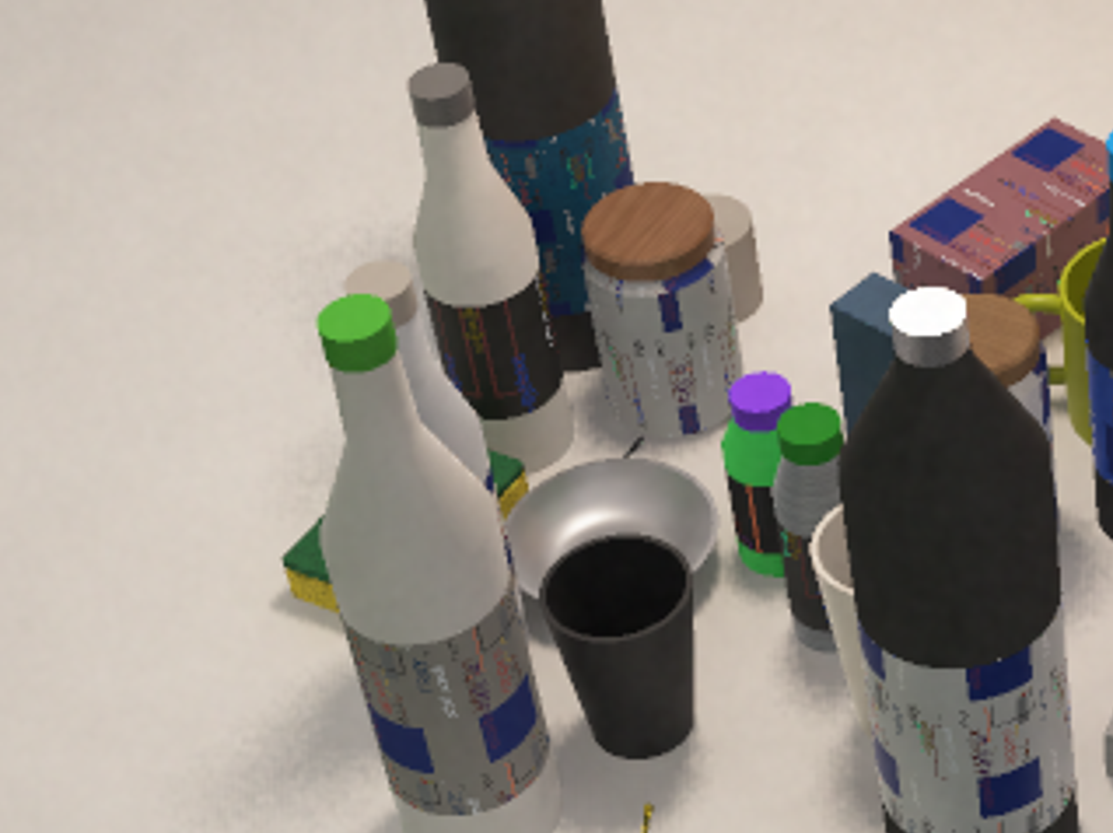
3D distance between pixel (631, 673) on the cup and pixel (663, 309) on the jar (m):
0.23
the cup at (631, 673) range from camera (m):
1.48
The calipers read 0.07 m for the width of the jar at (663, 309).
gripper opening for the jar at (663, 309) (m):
0.07
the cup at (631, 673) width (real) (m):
0.06
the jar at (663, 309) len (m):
0.13
